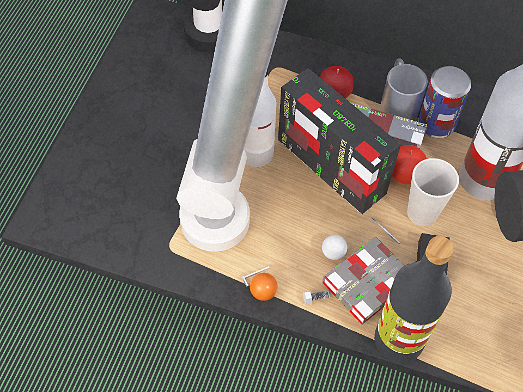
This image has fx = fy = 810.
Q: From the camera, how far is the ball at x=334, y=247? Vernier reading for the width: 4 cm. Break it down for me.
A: Real size ≈ 4.0 cm, as given
Edge pixels: (322, 247), (347, 247)
Apparent size = 347 - 322 = 25 px
Depth = focal length · real size / apparent size = 810 · 4.0 / 25 = 129.6 cm
